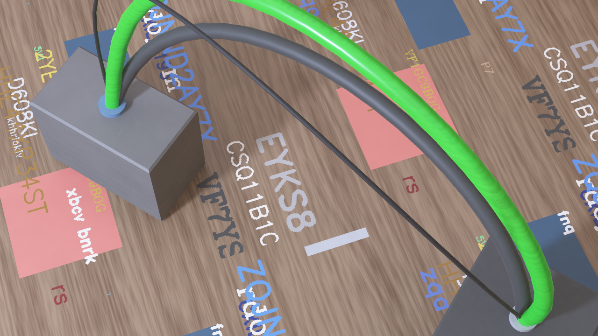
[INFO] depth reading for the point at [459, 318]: 29 inches
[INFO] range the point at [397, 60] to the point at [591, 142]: 8 inches
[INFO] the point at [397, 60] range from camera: 39.3 inches
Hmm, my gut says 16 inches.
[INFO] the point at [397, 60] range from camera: 39.3 inches
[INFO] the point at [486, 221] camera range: 27 inches
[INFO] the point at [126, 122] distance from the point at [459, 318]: 12.7 inches
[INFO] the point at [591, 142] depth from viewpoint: 37.7 inches
